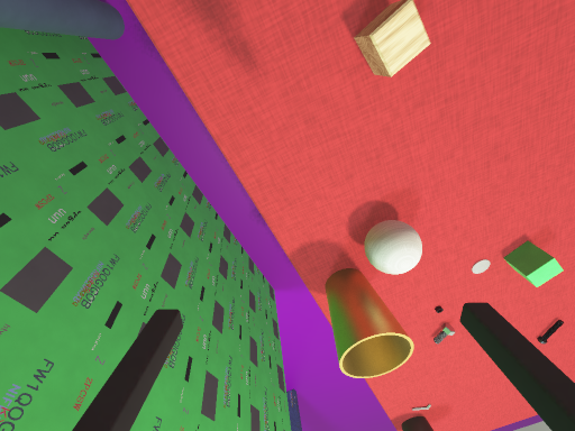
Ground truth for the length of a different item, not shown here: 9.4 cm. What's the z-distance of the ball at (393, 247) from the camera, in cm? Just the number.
25.3

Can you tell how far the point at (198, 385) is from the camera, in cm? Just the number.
59.8

